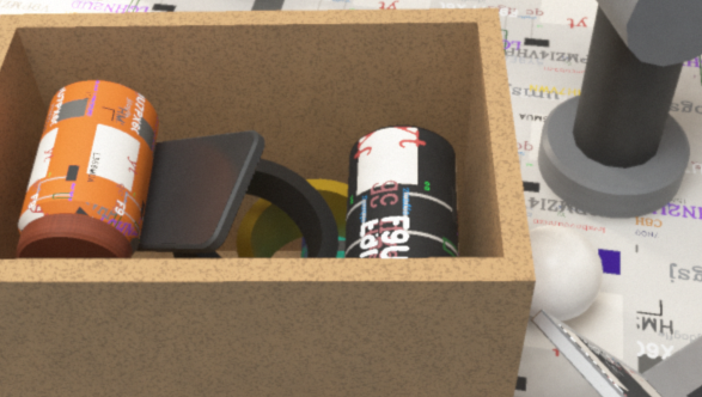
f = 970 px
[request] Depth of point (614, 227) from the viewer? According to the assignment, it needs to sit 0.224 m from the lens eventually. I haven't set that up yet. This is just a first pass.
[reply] ~0.743 m
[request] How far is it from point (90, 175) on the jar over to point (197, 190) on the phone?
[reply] ~0.057 m
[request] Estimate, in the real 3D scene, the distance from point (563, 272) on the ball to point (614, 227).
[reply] ~0.121 m
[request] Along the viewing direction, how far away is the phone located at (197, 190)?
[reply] ~0.528 m
